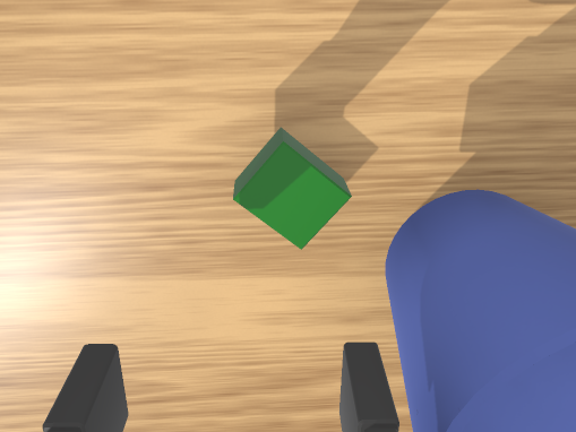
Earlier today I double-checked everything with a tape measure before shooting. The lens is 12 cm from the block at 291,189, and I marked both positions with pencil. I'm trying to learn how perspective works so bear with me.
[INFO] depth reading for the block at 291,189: 12 cm.
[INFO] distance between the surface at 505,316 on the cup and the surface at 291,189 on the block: 6 cm.
